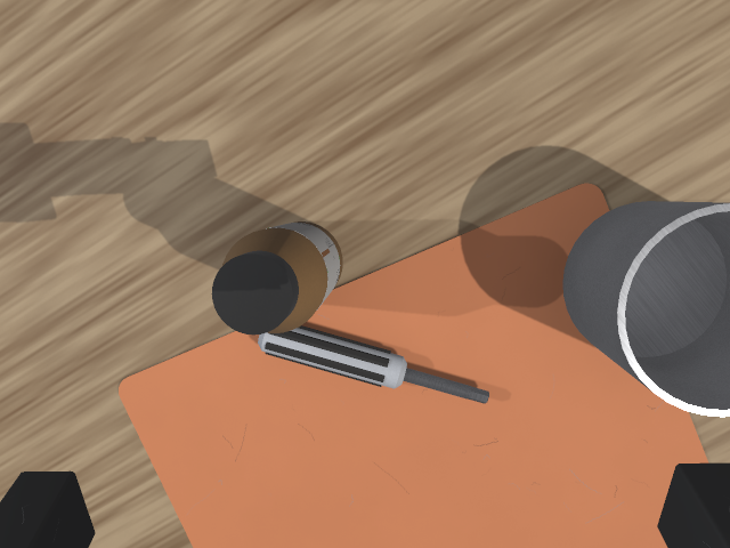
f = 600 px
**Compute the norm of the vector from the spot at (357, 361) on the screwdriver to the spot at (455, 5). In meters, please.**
I'd say 0.19 m.

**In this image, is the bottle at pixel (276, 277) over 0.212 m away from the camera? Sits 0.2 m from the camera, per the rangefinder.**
No

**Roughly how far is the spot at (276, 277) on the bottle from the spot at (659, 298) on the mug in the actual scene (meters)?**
It comes to 0.191 m.

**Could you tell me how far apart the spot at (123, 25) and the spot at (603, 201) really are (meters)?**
I get 0.246 m.

